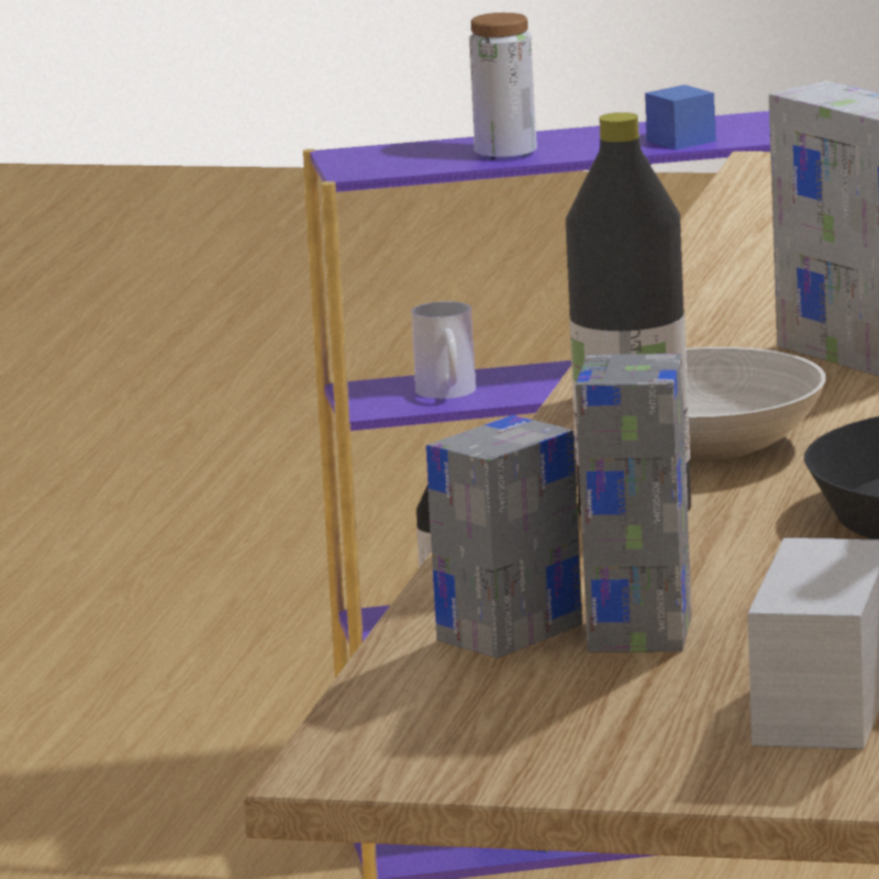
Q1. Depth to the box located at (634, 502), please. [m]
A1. 3.42 m.

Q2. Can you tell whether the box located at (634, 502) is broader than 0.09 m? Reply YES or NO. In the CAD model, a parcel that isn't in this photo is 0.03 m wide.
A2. NO.

